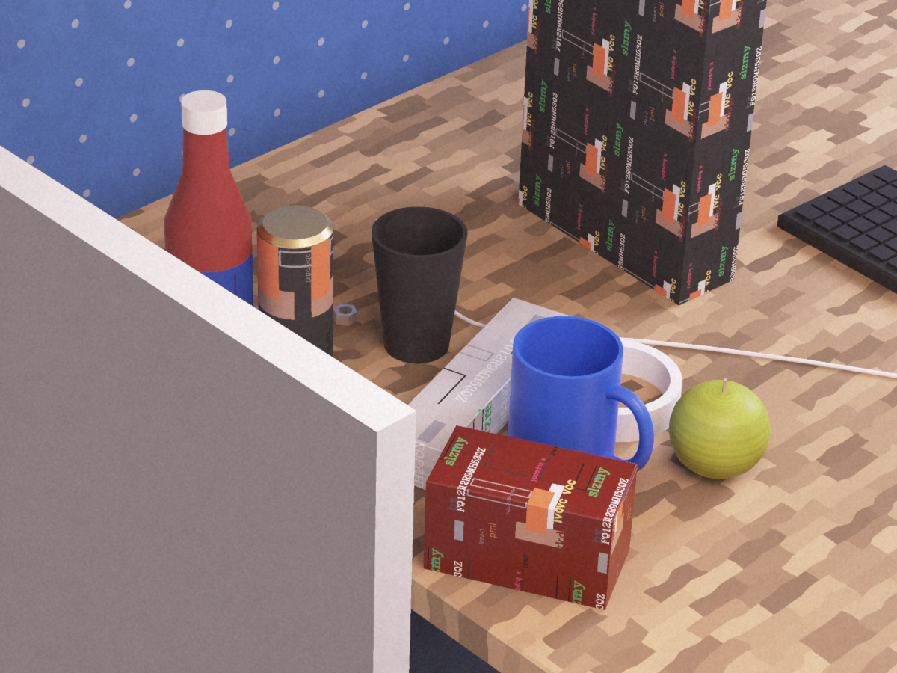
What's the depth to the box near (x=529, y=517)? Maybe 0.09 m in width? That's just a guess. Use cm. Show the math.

Actual span ≈ 9.5 cm
Opposite edges: (512, 588), (543, 444)
Span in the image = √((543 − 512)² + (588 − 444)²) = 147 px
Focal length ≈ 2350 px
Depth = focal length × actual span ÷ span in the image = 2350 × 9.5 ÷ 147 = 151.9 cm
